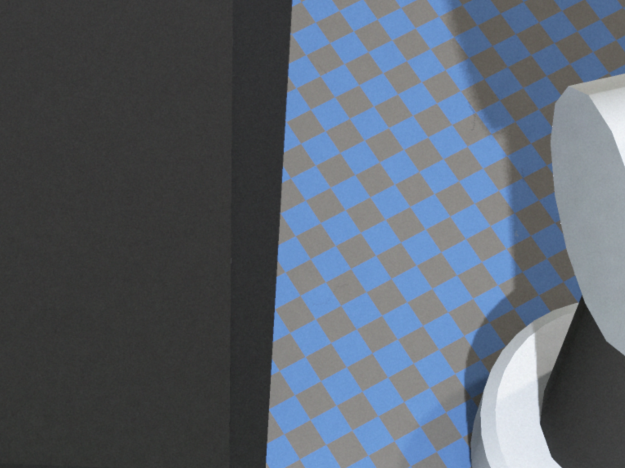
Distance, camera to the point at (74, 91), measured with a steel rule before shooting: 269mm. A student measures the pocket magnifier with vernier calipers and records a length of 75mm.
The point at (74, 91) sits 269mm from the camera.
